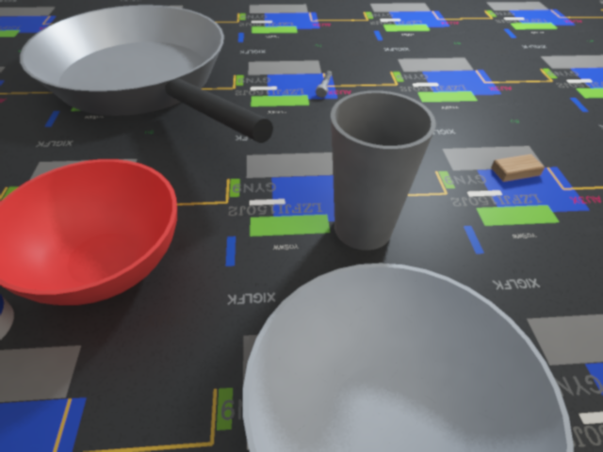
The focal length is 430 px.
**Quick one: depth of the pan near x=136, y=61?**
around 0.584 metres

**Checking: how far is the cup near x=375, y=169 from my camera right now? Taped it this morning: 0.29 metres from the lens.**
0.29 metres

